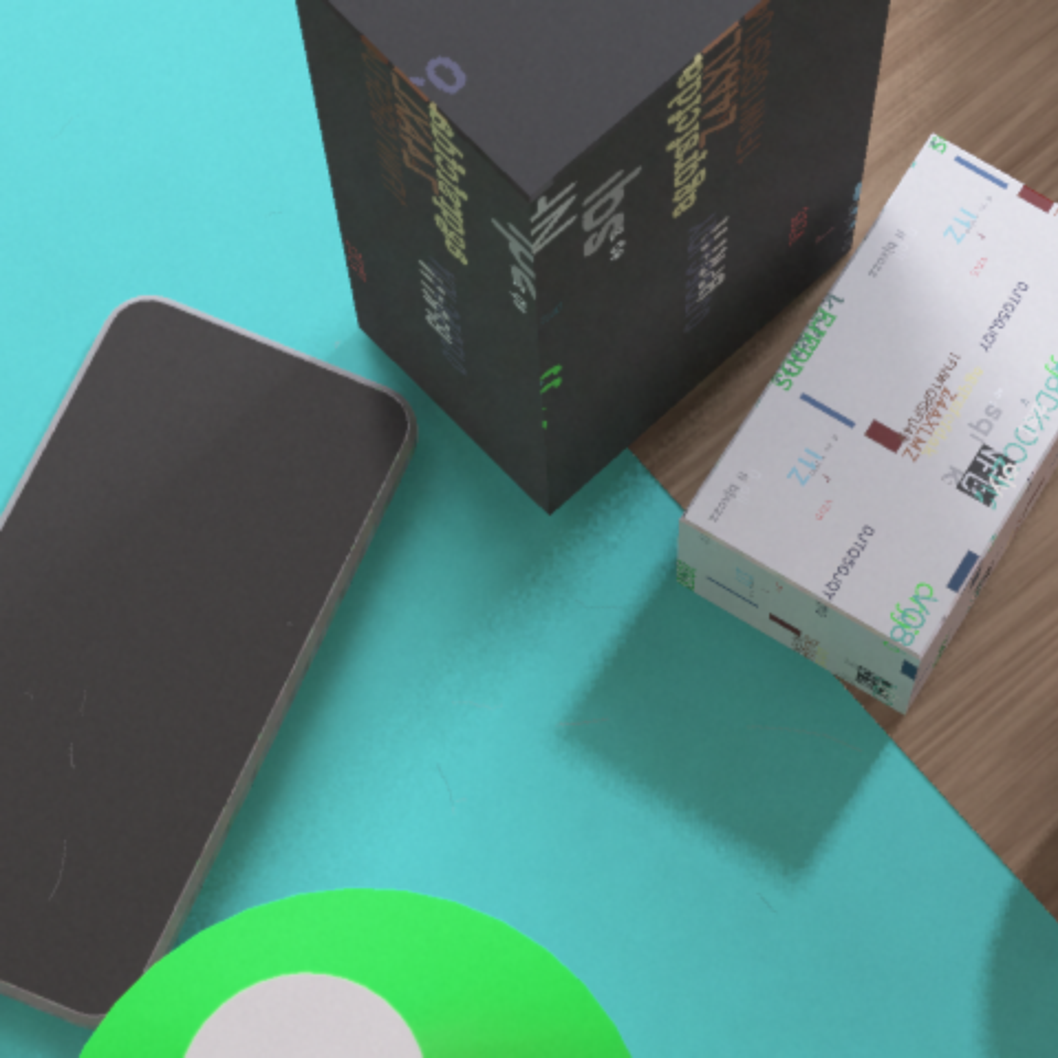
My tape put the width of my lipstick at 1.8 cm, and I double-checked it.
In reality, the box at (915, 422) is 6.3 cm wide.
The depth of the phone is 73 cm.
